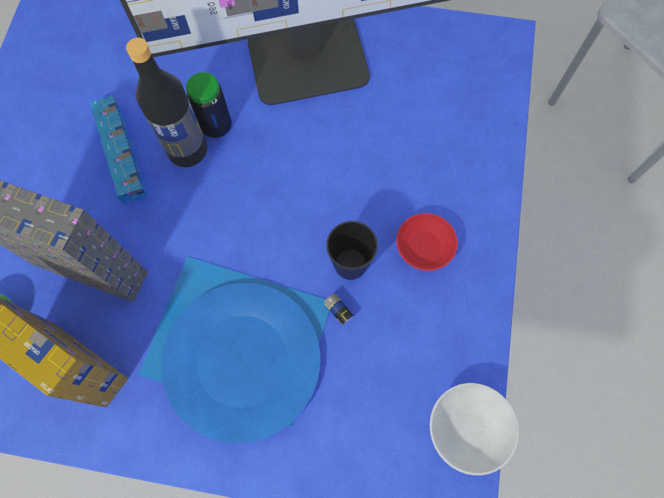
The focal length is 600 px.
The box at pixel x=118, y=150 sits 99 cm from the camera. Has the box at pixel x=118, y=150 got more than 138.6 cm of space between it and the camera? nope
